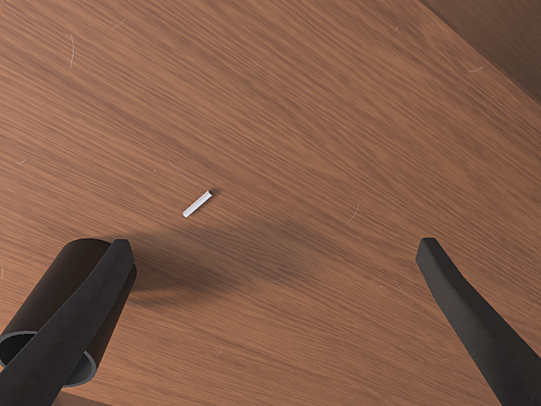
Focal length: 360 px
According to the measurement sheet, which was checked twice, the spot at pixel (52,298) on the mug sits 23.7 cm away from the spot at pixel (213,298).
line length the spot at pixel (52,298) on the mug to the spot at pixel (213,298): 23.7 cm
